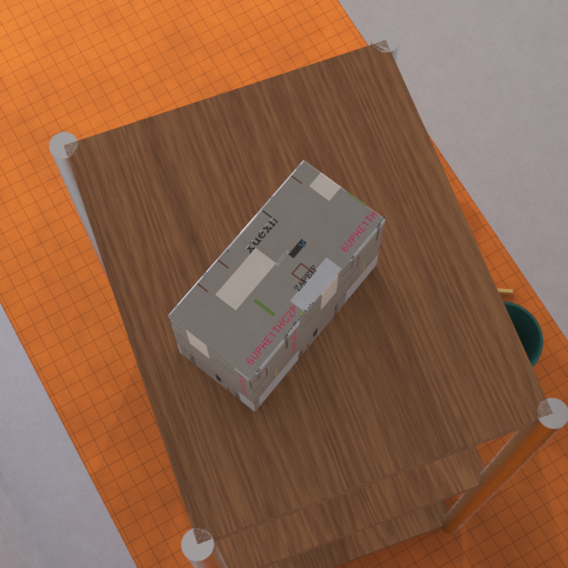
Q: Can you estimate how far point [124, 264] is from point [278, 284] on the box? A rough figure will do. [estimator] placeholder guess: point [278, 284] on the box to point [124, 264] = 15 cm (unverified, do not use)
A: 14 cm
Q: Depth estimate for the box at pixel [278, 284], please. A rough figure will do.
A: 69 cm
